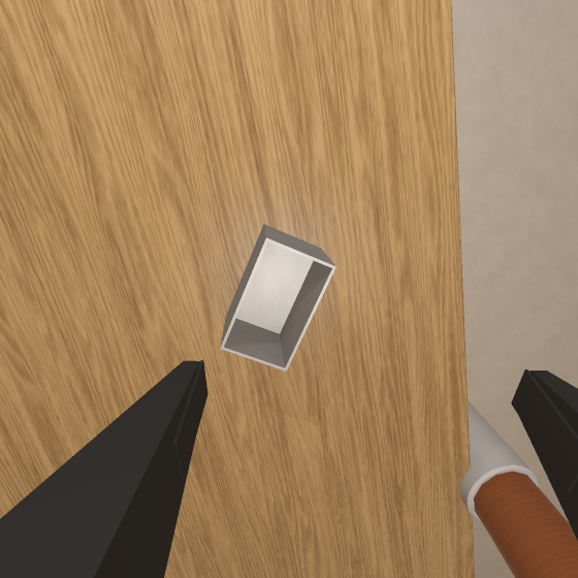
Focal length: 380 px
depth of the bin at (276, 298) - 375 mm.
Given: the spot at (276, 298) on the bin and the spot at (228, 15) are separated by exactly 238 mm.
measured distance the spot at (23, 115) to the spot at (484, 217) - 1247 mm.
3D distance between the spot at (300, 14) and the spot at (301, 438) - 405 mm.
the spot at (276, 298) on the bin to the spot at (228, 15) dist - 238 mm.
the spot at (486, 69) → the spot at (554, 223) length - 536 mm.
